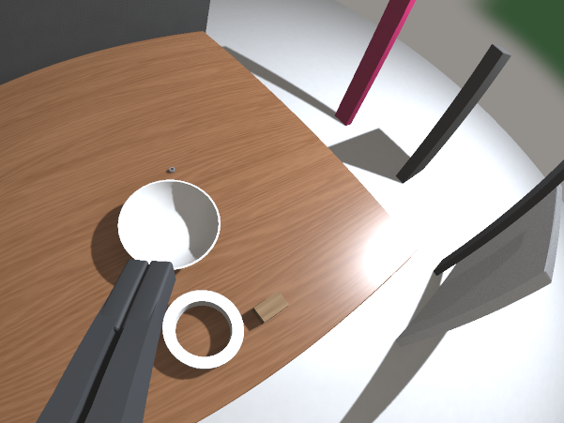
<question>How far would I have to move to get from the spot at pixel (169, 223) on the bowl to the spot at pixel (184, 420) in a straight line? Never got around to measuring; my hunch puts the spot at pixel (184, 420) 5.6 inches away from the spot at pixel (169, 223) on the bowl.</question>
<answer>I get 11.6 inches.</answer>
